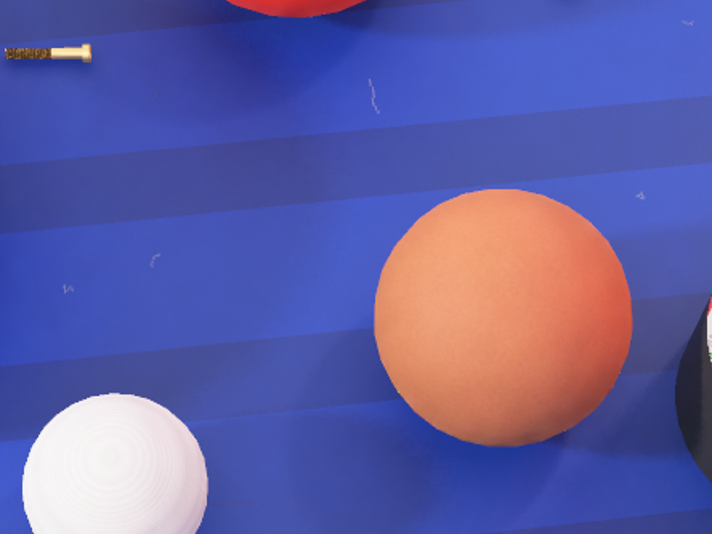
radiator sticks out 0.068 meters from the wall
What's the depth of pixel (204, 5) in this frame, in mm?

528 mm.

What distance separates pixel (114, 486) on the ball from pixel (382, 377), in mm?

80 mm.

